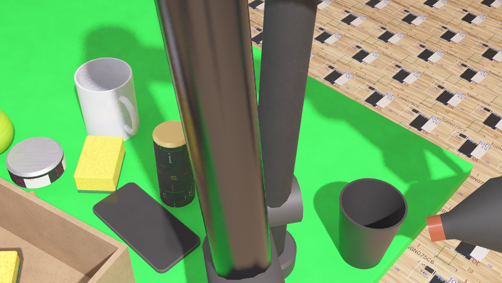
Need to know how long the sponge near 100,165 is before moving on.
3.7in.
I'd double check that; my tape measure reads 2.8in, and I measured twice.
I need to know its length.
2.8in.
